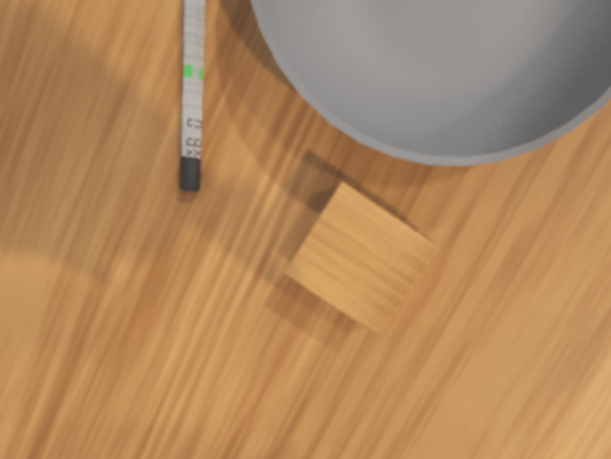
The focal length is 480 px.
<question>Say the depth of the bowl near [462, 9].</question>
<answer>19.2 cm</answer>
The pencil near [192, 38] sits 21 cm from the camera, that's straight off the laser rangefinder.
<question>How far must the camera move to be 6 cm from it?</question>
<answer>15 cm</answer>
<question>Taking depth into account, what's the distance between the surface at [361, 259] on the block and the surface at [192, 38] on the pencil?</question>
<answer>11.1 cm</answer>
